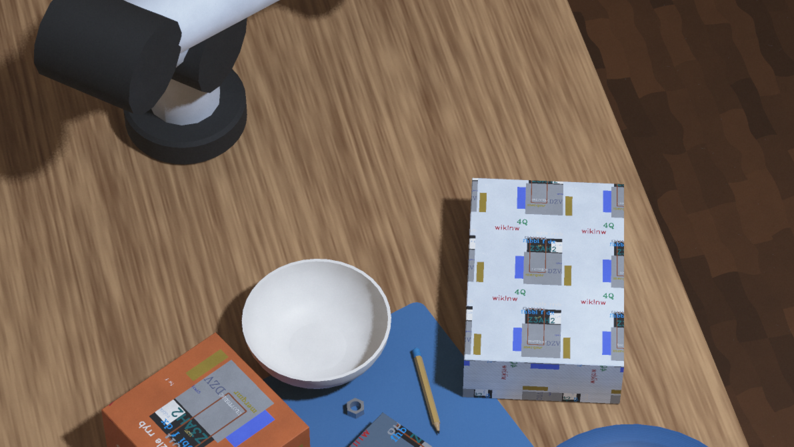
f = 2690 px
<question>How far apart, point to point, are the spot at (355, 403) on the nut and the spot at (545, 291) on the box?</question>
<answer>21 cm</answer>
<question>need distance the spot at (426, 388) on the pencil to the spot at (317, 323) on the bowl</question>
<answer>13 cm</answer>
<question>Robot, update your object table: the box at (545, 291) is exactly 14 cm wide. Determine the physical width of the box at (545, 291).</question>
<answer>14 cm</answer>
